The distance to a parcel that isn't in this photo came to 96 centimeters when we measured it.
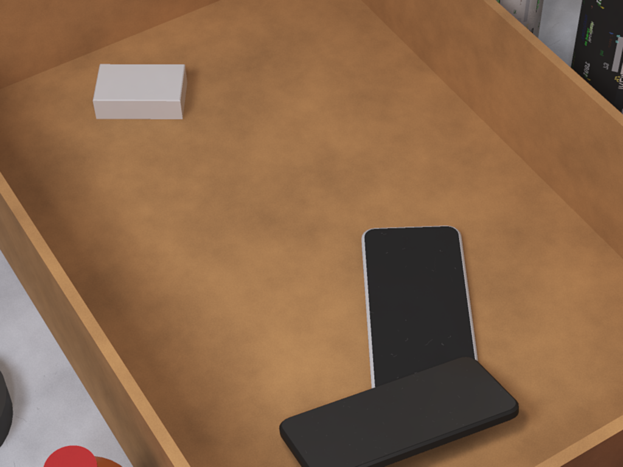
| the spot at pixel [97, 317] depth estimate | 98 centimeters |
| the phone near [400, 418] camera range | 88 centimeters |
